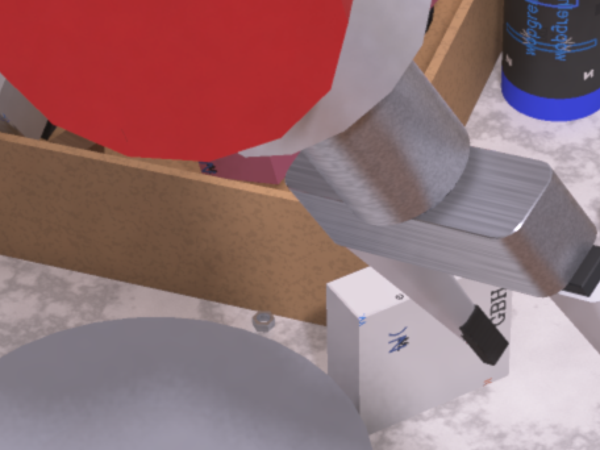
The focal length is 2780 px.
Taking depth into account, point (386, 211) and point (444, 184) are 20 mm apart.
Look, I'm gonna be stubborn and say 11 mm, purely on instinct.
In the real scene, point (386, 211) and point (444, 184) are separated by 20 mm, point to point.
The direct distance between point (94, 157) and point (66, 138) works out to 99 mm.
